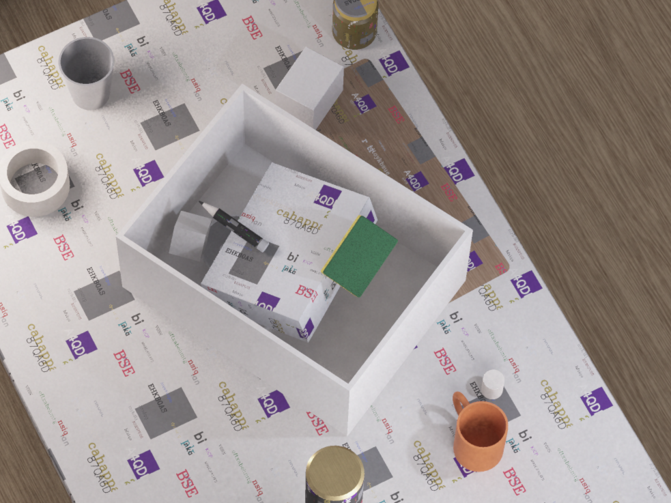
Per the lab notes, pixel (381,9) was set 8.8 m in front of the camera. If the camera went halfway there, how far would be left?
4.4 m

